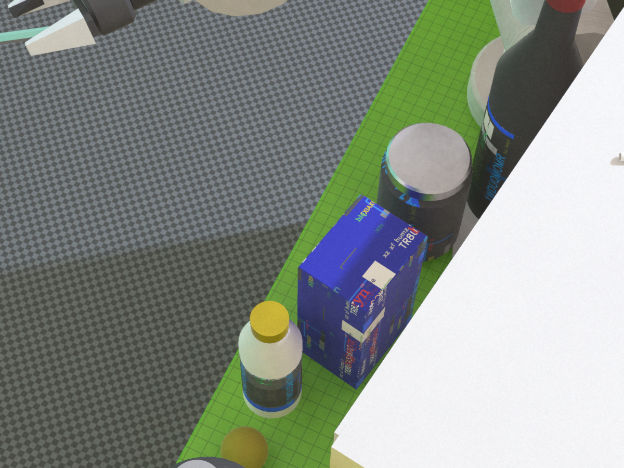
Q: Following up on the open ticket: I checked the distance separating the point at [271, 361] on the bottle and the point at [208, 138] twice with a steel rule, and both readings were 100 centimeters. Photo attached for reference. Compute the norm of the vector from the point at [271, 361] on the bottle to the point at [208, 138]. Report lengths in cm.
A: 100 centimeters.
